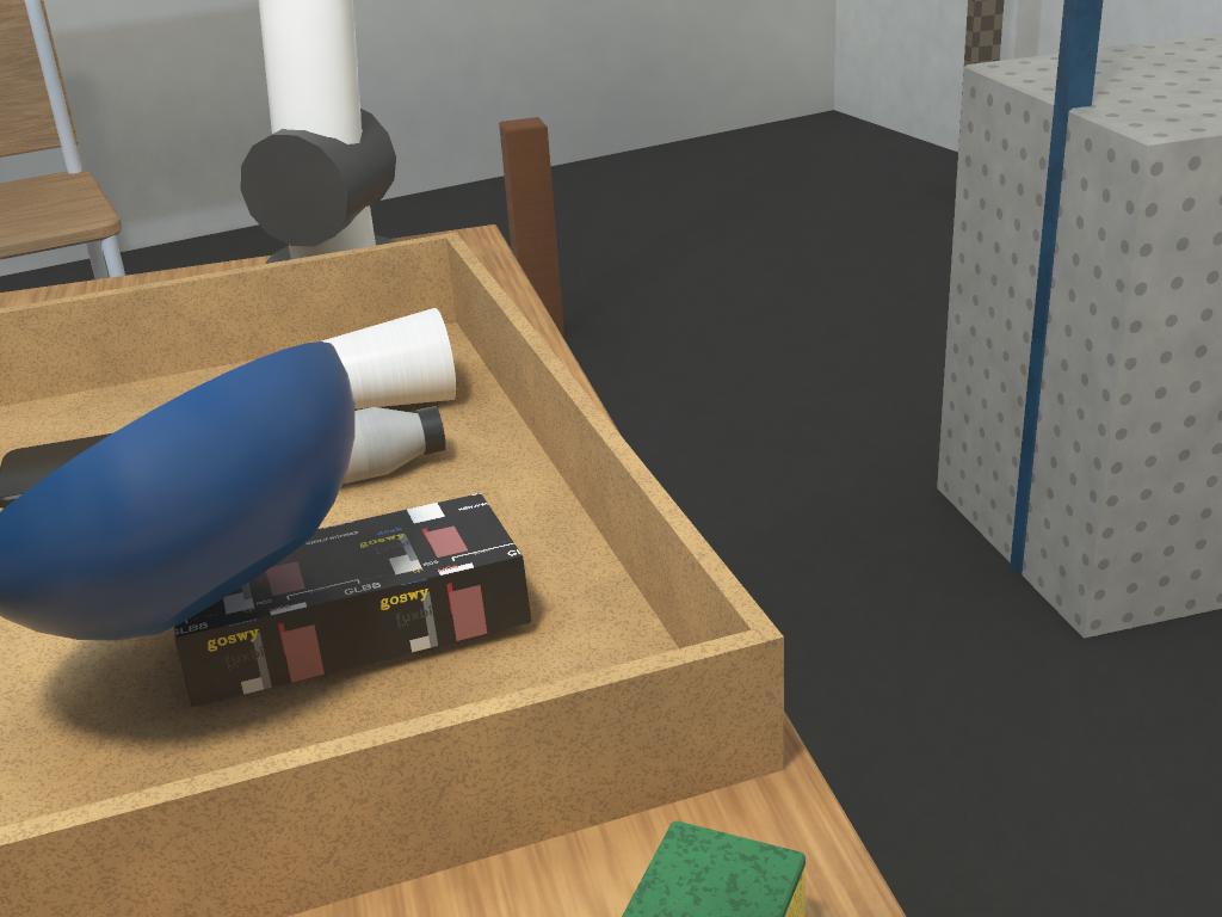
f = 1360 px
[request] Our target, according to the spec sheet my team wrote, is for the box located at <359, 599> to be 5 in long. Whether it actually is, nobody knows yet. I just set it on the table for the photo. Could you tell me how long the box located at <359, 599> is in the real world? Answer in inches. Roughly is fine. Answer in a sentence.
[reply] The true length of the box located at <359, 599>, not its pixel size, is 7 in.
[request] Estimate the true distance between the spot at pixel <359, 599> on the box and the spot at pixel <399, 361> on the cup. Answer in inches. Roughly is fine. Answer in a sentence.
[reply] A string stretched from the spot at pixel <359, 599> on the box to the spot at pixel <399, 361> on the cup would measure 11 in.
